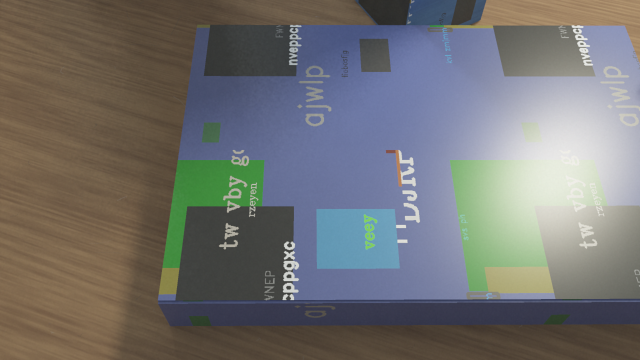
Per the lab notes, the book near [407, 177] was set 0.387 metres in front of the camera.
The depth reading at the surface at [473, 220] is 0.371 metres.
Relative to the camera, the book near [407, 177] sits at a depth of 0.387 metres.
